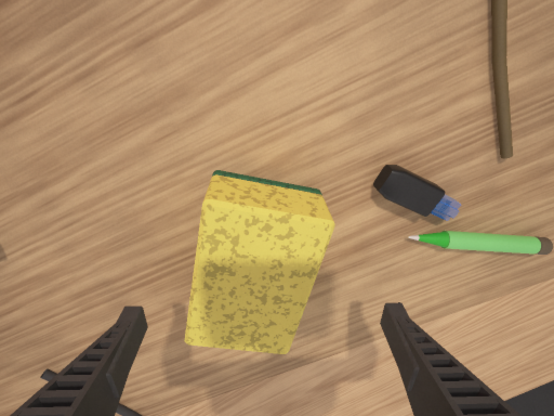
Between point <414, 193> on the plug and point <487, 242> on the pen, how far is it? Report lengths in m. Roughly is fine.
Looks like 0.06 m.
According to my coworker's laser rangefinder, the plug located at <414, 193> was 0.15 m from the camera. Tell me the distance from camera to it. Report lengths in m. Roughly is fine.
The stated value is 0.15 m.
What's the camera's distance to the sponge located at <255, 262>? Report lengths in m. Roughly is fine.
0.14 m.
